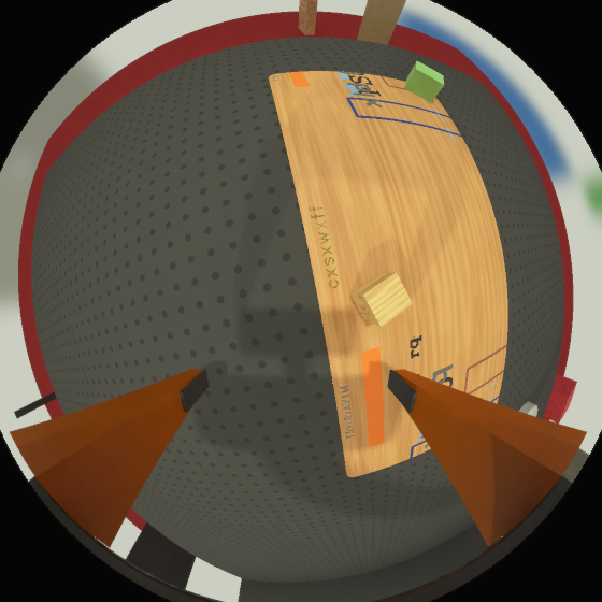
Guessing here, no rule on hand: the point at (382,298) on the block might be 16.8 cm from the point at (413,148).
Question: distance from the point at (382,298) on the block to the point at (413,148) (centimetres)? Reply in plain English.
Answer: From the point at (382,298) on the block to the point at (413,148) it is 14.3 cm.

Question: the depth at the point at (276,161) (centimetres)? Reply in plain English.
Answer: The distance from the camera to the point at (276,161) is 12.3 cm.

